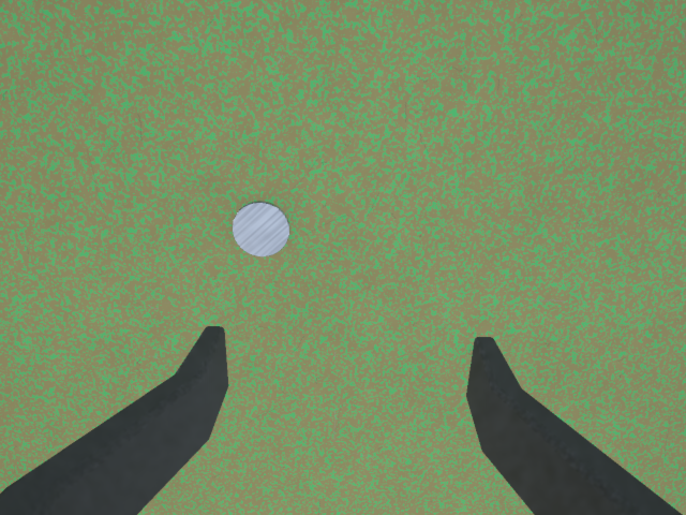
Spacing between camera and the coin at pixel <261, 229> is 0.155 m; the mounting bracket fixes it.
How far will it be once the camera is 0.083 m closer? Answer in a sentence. That would be 0.072 m.
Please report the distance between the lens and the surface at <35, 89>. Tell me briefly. 0.143 m from the camera.
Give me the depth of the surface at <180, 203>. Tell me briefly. 0.154 m from the camera.
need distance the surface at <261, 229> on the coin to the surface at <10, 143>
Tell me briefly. 0.072 m
